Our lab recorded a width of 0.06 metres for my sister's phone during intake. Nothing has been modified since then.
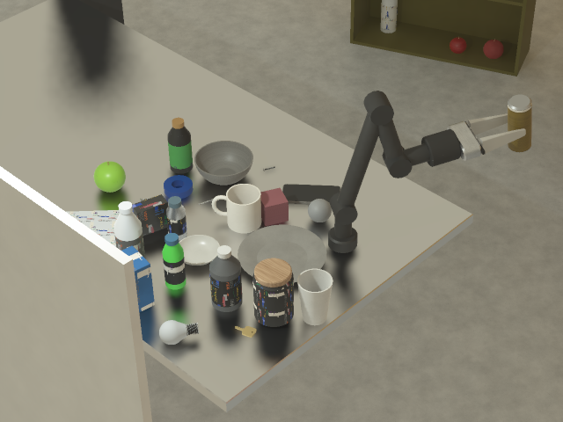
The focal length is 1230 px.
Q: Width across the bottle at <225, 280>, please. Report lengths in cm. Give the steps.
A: Distance from the camera ≈ 266.8 cm
Opposite edges: (211, 279), (240, 277)
Size in pixels = √((240 - 211)² + (279 - 277)²) = 29 px
Actual size = distance from the camera × size in pixels / focal length = 266.8 × 29 / 1230 = 6.3 cm
